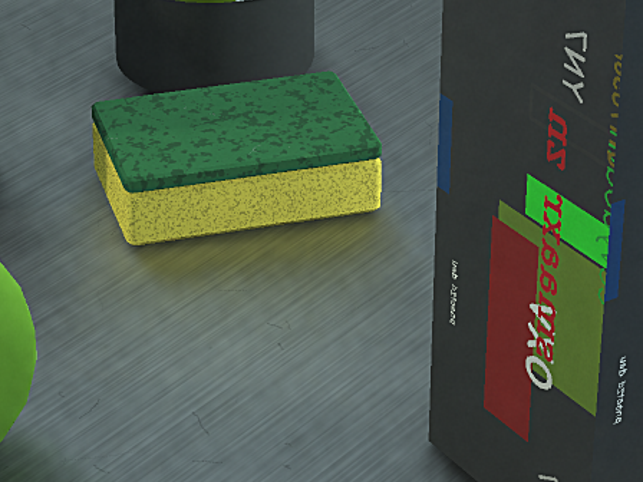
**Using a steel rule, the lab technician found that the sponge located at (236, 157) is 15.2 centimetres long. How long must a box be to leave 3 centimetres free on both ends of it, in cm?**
21.2

